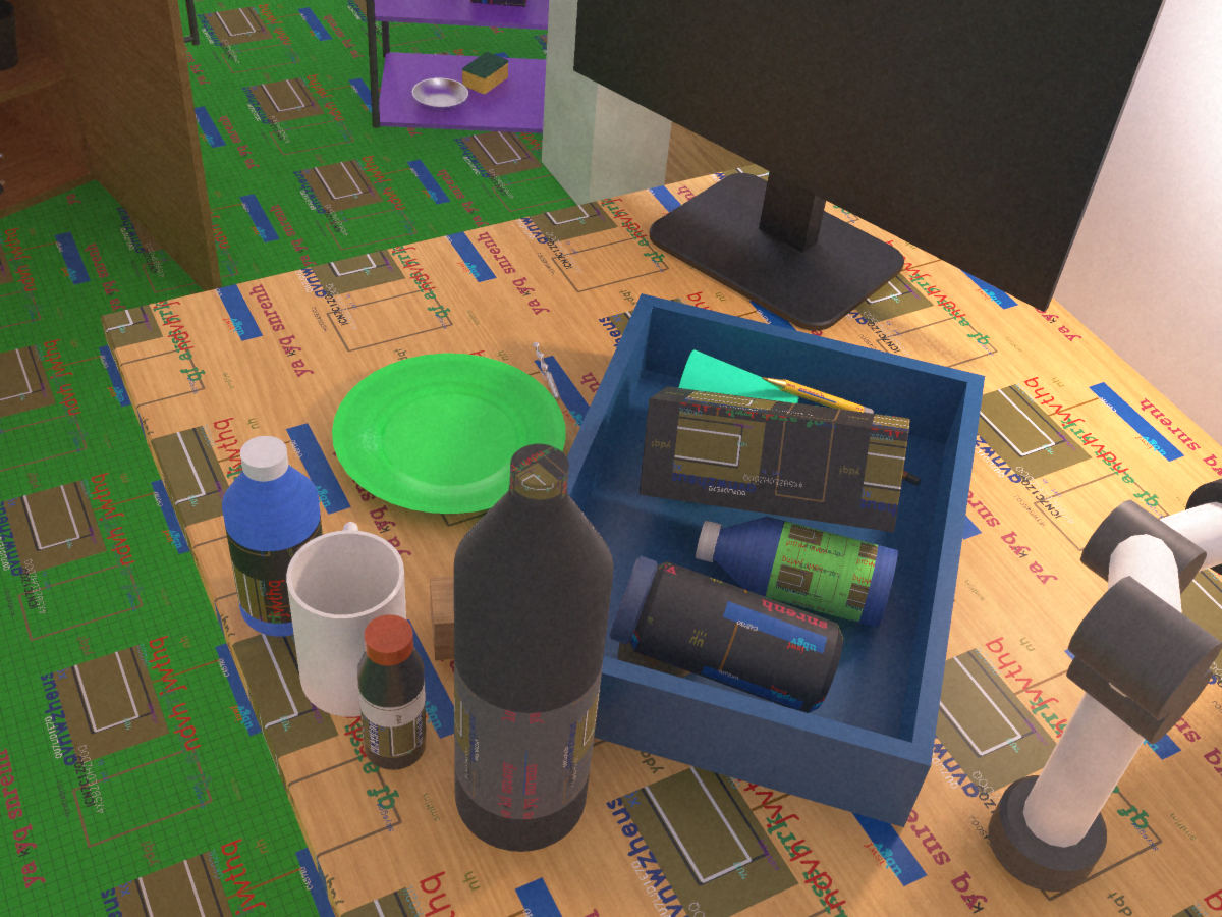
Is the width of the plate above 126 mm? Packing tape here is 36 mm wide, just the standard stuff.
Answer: yep
